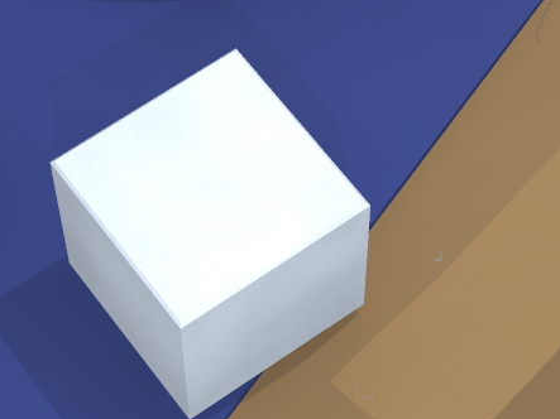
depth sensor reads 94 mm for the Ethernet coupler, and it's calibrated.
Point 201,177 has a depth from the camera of 490 mm.
